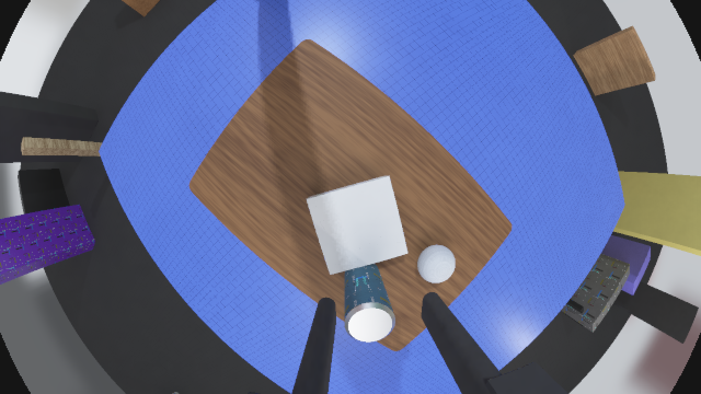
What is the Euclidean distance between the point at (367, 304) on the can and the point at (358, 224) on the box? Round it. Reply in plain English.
Roughly 11 cm in a straight line.
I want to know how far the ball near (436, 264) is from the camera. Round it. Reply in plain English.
29 cm or so.
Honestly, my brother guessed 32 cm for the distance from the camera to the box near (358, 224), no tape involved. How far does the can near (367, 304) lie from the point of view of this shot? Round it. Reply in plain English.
21 cm.
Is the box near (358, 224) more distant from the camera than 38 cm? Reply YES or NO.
NO
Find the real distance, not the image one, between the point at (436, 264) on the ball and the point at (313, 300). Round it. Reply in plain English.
Straight line: 20 cm.
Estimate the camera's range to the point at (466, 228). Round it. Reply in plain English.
34 cm from the camera.
